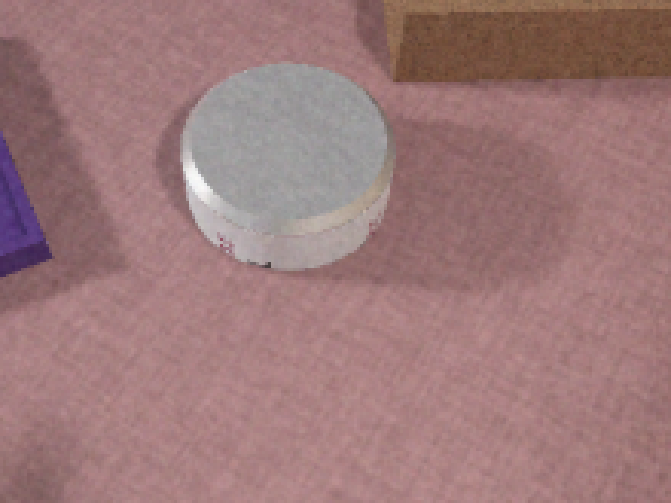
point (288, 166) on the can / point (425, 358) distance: 0.091 m
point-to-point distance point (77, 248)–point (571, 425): 0.205 m
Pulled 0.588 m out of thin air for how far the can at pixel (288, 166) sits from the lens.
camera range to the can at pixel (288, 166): 0.334 m
